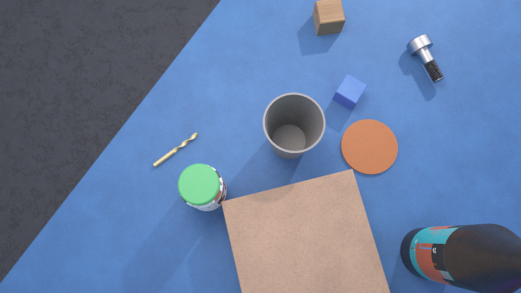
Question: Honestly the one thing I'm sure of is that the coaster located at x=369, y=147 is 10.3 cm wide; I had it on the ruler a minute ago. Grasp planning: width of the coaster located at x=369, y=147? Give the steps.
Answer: Actual size ~ 10.3 cm (your figure)
So the width is 10.3 cm.
